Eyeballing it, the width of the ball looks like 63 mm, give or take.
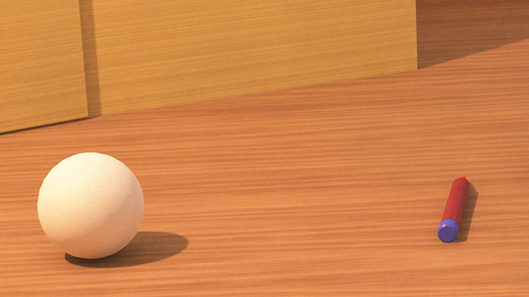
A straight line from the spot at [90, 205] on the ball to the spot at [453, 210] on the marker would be 235 mm long.
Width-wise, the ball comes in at 65 mm.
